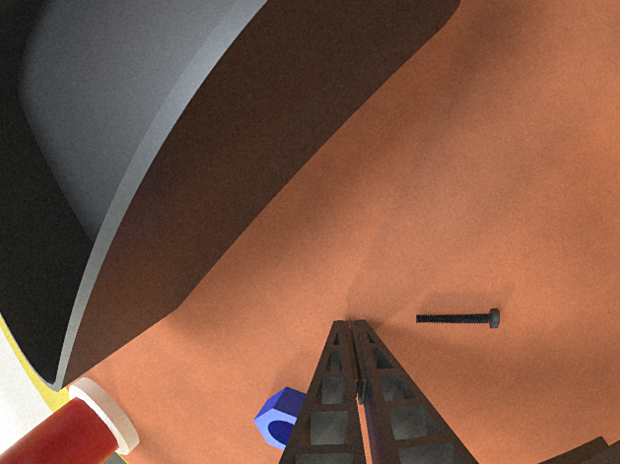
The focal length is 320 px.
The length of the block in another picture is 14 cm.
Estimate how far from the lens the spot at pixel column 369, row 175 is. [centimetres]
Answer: about 11 cm
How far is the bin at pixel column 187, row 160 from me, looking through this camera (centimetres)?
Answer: about 5 cm
